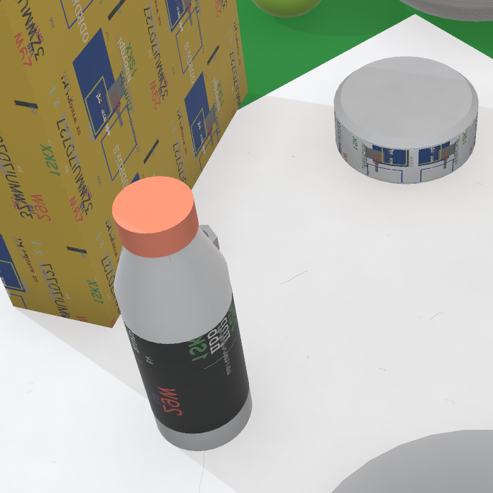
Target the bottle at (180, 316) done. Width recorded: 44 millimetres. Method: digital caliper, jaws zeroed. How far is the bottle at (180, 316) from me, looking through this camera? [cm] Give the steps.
Physical size ≈ 4.4 cm (your figure)
Edge pixels: (126, 329), (233, 297)
Size in pixels = √((233 − 126)² + (329 − 297)²) = 112 px
Focal length ≈ 940 px
Depth = focal length × physical size ÷ size in pixels = 940 × 4.4 ÷ 112 = 36.9 cm
